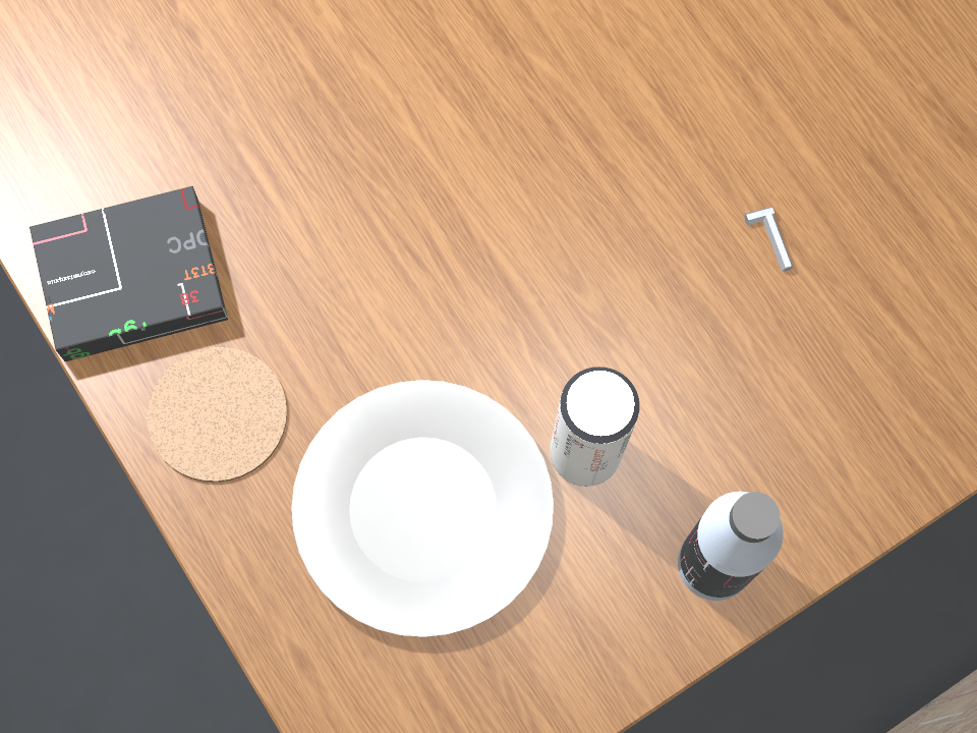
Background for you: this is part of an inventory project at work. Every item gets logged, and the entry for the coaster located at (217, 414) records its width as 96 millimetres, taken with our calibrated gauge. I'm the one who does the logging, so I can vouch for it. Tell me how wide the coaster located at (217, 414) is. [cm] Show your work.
Real span = 9.6 cm (as stated)
Answer: 9.6 cm
